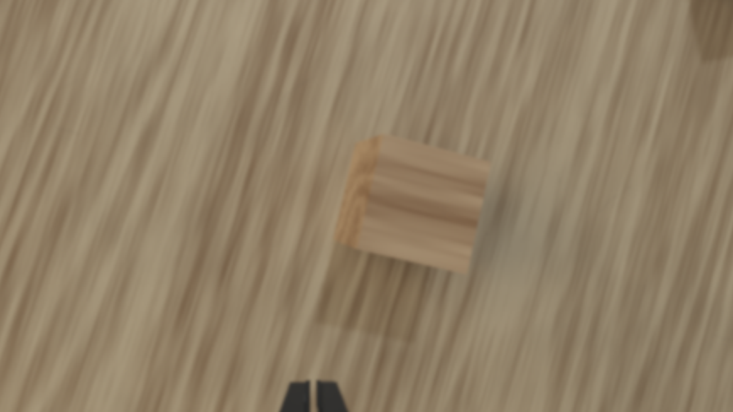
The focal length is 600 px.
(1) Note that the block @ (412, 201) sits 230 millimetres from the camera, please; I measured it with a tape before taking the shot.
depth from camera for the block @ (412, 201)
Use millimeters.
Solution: 230 millimetres.
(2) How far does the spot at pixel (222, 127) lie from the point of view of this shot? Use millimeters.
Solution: Roughly 254 millimetres.
